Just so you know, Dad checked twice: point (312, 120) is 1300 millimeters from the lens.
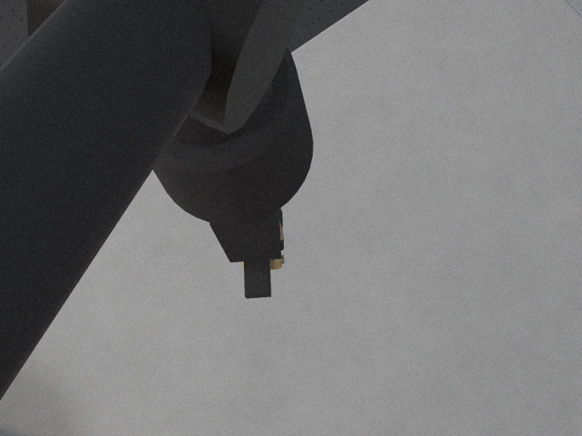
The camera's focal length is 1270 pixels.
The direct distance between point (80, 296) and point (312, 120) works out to 297 millimeters.
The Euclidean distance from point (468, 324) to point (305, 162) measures 505 millimeters.
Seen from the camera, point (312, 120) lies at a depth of 1300 millimeters.
